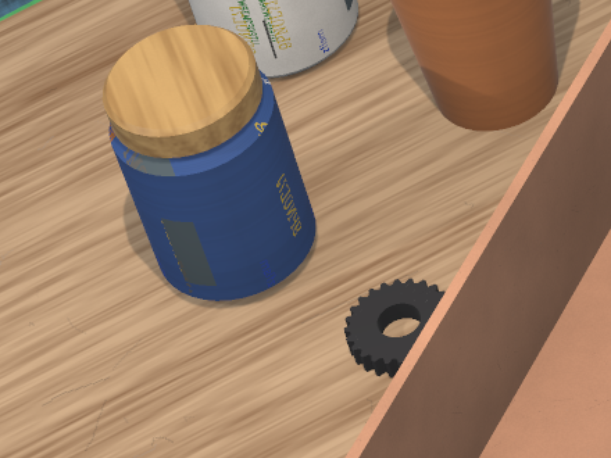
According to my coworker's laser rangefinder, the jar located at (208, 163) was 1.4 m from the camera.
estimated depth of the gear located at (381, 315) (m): 1.432
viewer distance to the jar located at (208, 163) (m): 1.4
